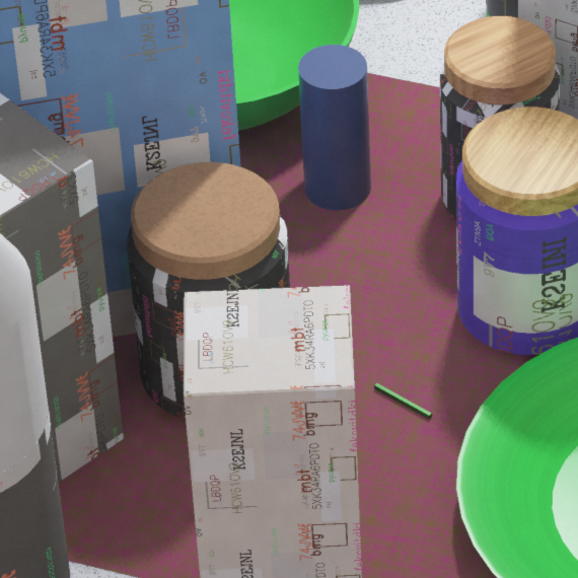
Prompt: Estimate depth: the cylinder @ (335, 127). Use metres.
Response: 1.76

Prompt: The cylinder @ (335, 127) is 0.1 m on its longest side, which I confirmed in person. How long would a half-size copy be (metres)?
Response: 0.05

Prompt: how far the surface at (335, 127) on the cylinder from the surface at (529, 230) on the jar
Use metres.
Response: 0.17

